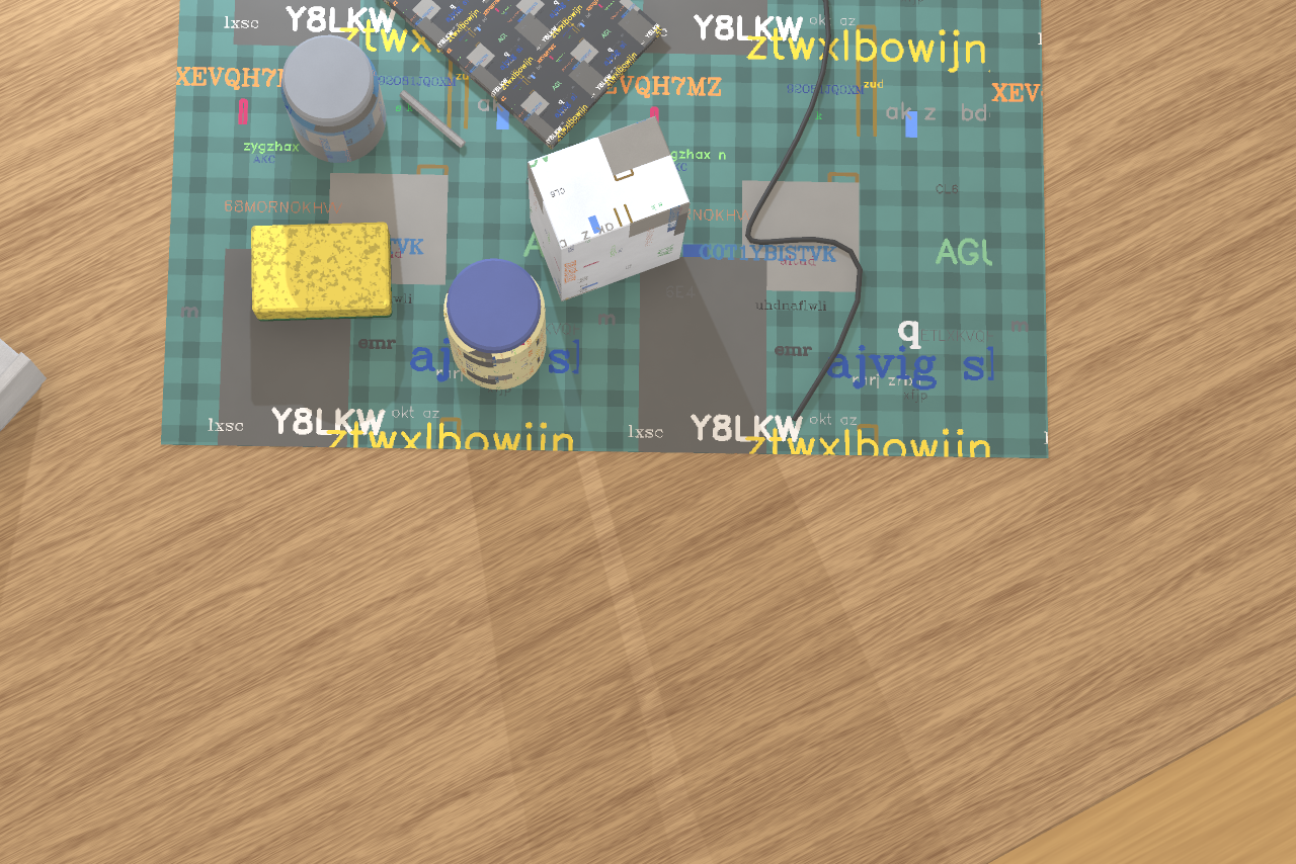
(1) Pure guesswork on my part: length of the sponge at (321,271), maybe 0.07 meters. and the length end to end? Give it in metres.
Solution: The overall length of the sponge at (321,271) works out to 0.1 meters.
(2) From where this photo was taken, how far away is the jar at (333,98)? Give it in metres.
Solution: The depth of the jar at (333,98) is 1.78 meters.
